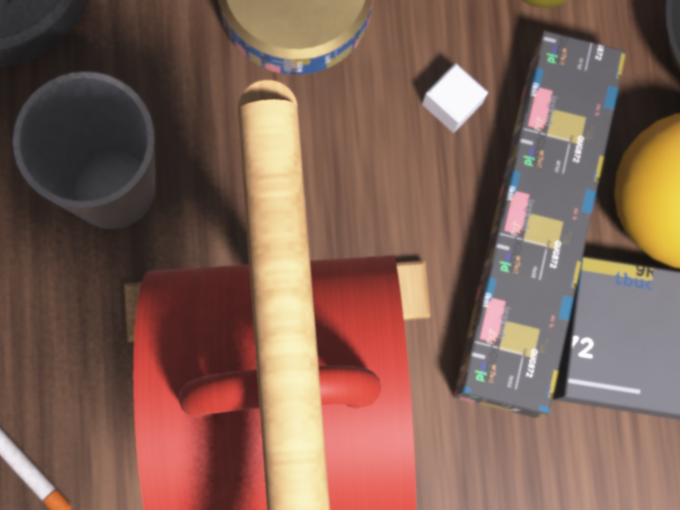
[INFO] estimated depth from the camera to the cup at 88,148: 66.8 centimeters
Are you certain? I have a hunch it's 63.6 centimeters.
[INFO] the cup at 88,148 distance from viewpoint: 66.8 centimeters
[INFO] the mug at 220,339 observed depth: 35.8 centimeters
